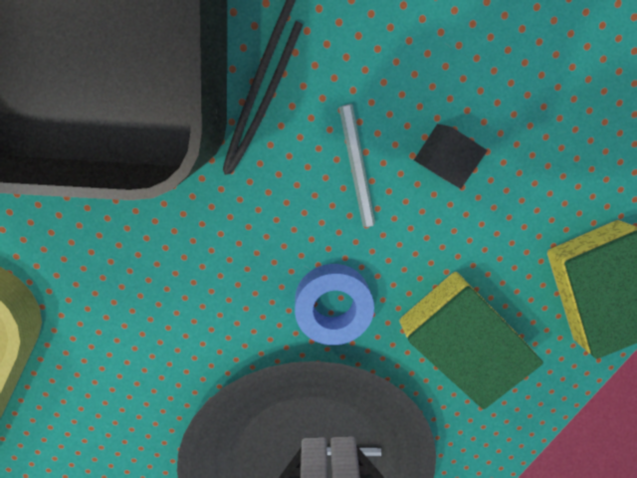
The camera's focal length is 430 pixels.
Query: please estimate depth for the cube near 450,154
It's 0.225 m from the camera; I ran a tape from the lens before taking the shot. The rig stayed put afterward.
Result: 0.225 m
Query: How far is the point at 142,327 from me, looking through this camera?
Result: about 0.274 m
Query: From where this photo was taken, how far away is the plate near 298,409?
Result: about 0.297 m
